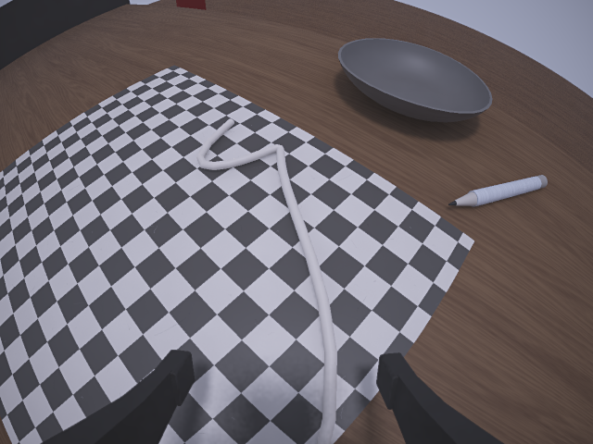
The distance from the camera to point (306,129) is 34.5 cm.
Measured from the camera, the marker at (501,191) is 27.9 cm away.
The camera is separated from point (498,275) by 23.7 cm.
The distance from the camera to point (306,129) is 34.5 cm.
